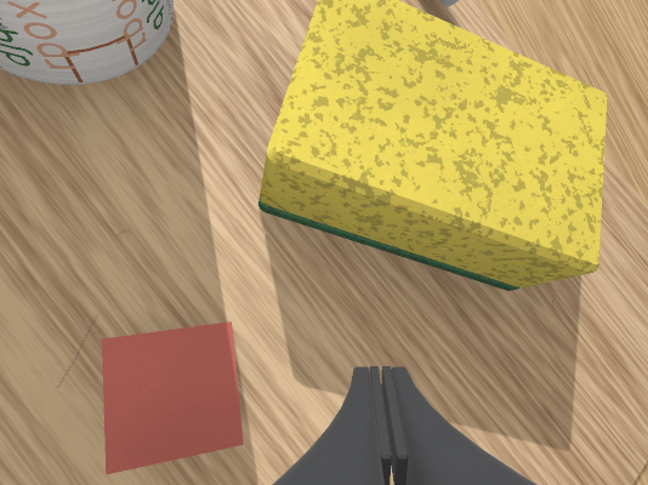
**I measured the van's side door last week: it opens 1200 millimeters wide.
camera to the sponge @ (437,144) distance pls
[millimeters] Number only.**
107

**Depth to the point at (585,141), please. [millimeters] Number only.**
120

